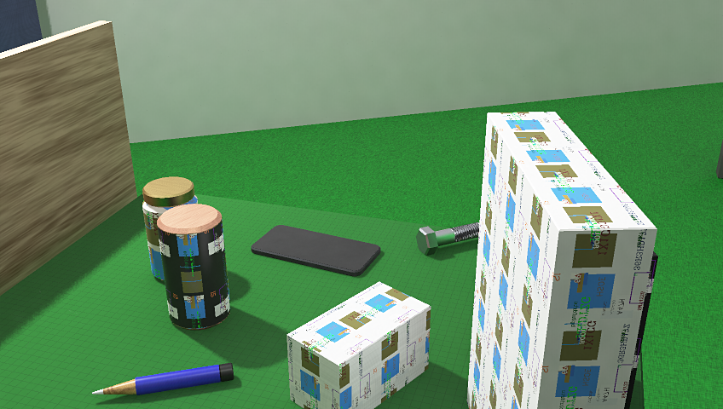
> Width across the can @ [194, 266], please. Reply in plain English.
Edge to edge, the can @ [194, 266] spans 2.5 in.
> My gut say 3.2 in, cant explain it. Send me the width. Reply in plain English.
The width across the can @ [194, 266] works out to 2.5 in.
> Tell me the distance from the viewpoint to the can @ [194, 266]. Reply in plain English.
The can @ [194, 266] sits 29.9 in from the camera.
